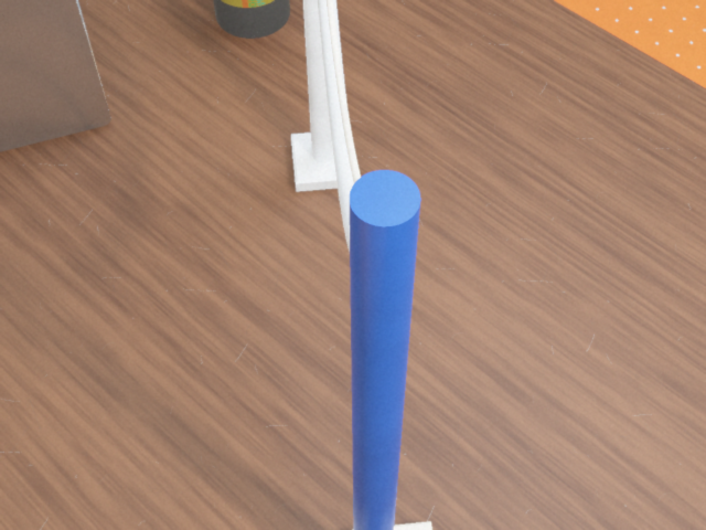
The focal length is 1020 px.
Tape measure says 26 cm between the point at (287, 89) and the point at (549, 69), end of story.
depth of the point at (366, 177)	36 cm.
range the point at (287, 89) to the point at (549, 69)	26 cm.
